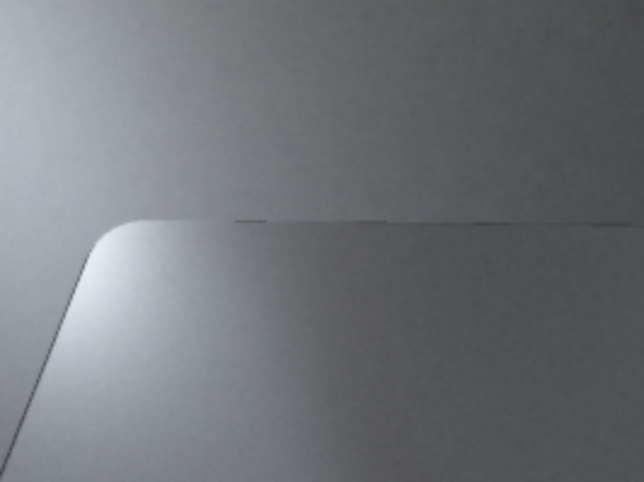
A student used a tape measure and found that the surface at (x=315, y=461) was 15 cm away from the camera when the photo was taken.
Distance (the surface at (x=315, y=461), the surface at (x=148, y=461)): 2 cm
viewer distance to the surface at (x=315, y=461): 15 cm
